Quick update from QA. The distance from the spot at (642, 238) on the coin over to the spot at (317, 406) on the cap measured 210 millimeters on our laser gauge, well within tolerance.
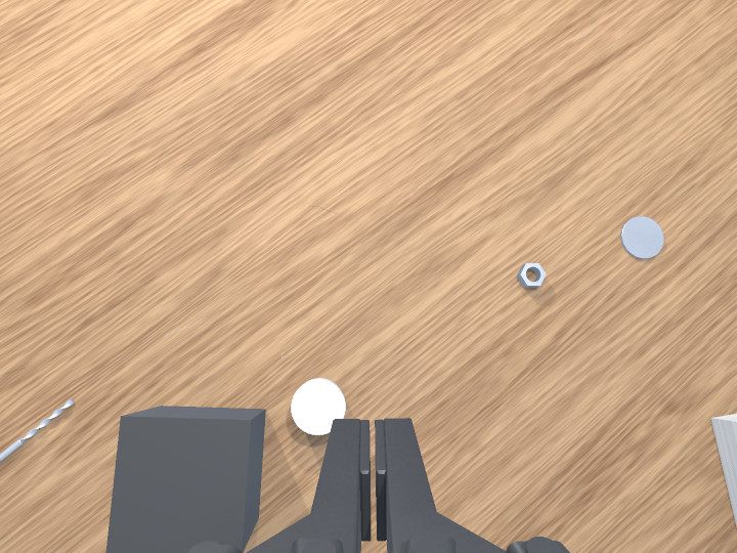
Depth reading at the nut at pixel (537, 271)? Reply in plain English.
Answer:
303 millimeters.
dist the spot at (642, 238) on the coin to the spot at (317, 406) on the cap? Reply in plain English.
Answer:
It comes to 210 millimeters.
